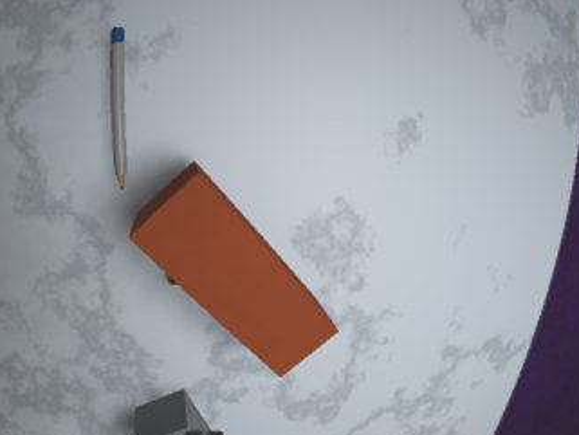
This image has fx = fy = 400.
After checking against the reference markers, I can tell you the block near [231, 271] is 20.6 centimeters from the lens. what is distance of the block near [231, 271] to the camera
The camera is 20.6 centimeters from the block near [231, 271].
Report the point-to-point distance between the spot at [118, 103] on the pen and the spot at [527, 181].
It comes to 31 centimeters.
